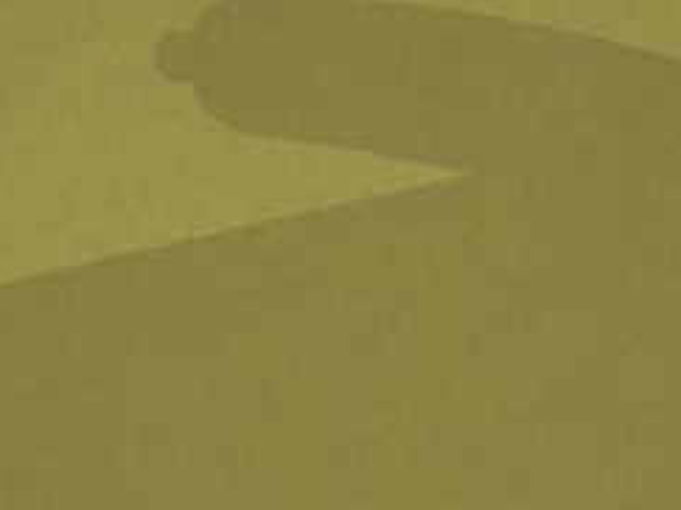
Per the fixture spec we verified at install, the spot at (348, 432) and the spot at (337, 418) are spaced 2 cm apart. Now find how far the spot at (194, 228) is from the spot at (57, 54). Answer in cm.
27.9

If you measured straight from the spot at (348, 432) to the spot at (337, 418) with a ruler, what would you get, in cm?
2

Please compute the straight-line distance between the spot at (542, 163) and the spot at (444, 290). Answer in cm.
18.9

